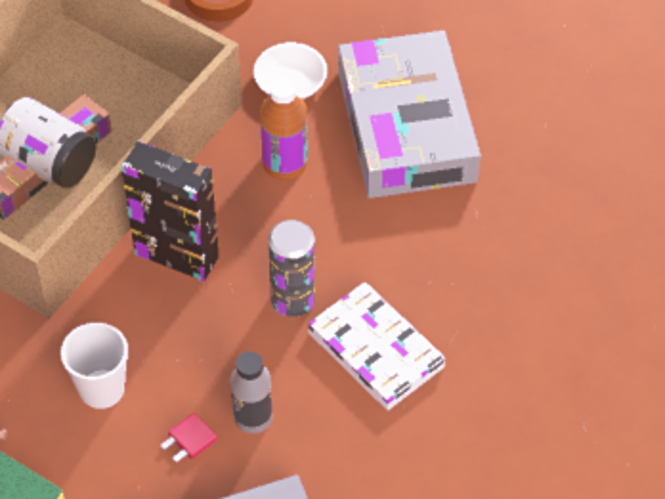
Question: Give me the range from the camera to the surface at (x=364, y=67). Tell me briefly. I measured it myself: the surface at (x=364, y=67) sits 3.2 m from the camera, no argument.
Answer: From what you told me, 3.2 m.

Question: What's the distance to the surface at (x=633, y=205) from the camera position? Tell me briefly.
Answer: The depth is 3.13 m.

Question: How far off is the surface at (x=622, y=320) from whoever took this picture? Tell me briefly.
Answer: 3 m.

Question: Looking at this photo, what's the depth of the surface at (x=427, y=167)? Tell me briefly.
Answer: 3.09 m.

